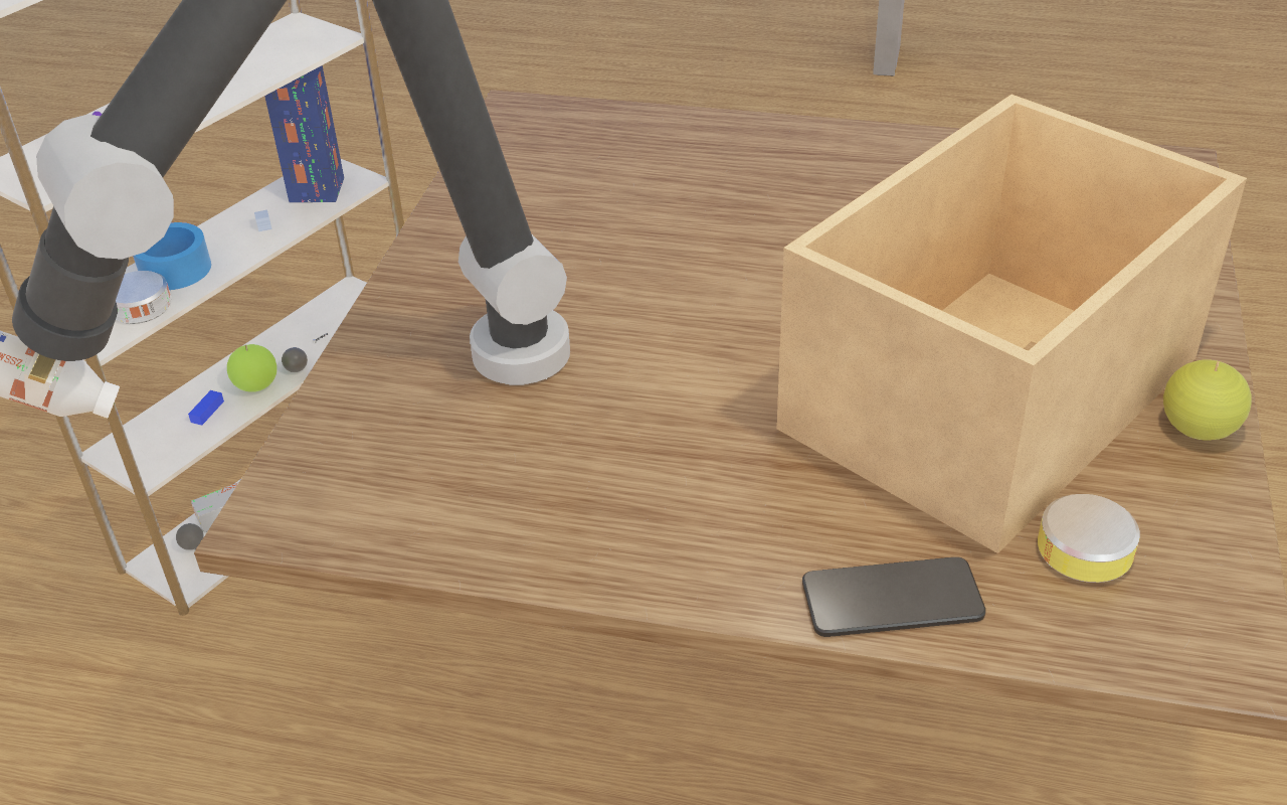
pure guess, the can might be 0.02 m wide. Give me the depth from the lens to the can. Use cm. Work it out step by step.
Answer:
Actual size ≈ 8.2 cm
Opposite edges: (1041, 526), (1135, 550)
Size in the image = sqrt((1135 - 1041)^2 + (550 - 526)^2) = 97 px
Focal length ≈ 1400 px
Distance = focal length * actual size / size in the image = 1400 * 8.2 / 97 = 118.4 cm
